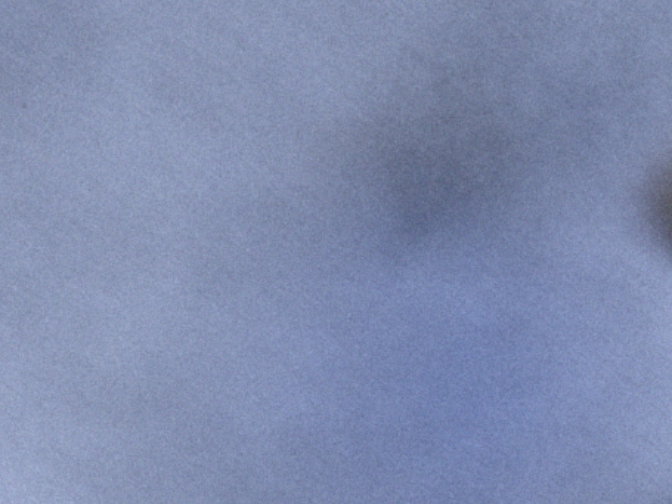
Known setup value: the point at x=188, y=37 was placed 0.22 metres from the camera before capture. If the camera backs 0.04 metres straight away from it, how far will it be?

0.26 metres.

